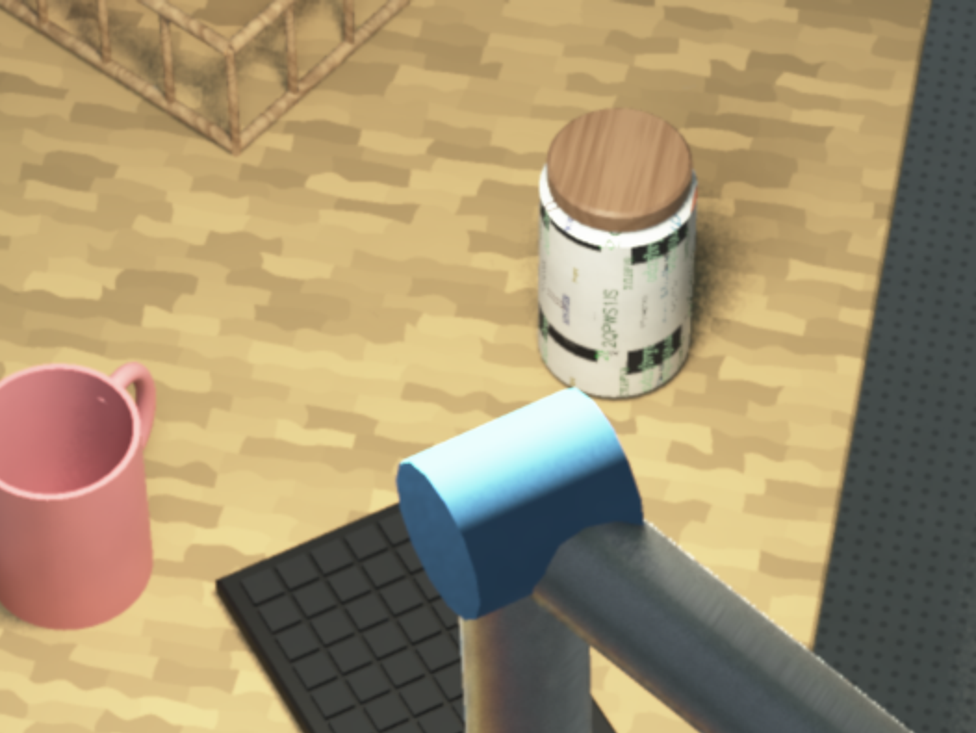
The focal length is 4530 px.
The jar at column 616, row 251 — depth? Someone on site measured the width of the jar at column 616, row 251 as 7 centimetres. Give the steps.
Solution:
True size: about 7.0 cm (as stated)
Opposite edges: (538, 249), (692, 254)
Size in pixels = sqrt((692 - 538)^2 + (254 - 249)^2) = 154 px
Depth = focal length * true size / size in pixels = 4530 * 7.0 / 154 = 205.9 cm
